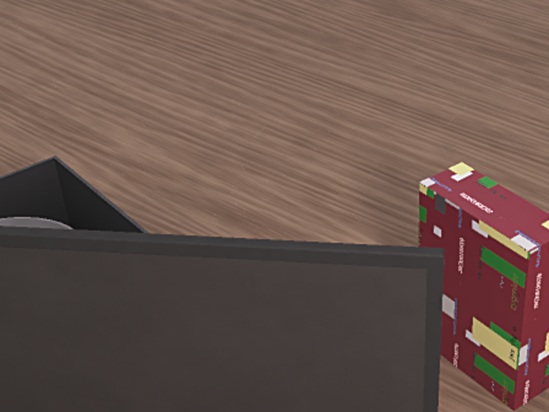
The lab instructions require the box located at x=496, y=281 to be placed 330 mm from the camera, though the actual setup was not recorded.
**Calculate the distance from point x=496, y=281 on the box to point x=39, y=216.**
606 mm

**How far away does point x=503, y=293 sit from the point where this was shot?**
1007 mm

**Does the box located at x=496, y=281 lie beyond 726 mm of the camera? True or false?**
True

